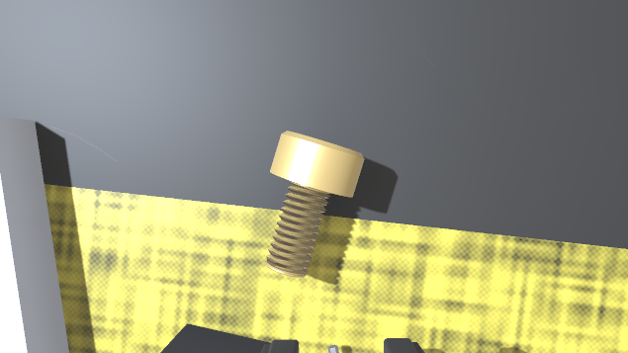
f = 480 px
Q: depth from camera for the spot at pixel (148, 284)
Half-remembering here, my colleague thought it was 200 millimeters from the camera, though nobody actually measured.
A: 236 millimeters
